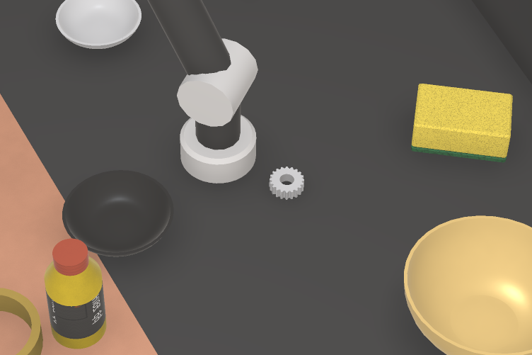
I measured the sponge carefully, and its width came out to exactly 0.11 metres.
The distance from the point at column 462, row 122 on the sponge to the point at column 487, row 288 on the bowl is 0.21 metres.
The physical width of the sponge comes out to 0.11 metres.
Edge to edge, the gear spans 0.04 metres.
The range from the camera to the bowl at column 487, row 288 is 1.58 metres.
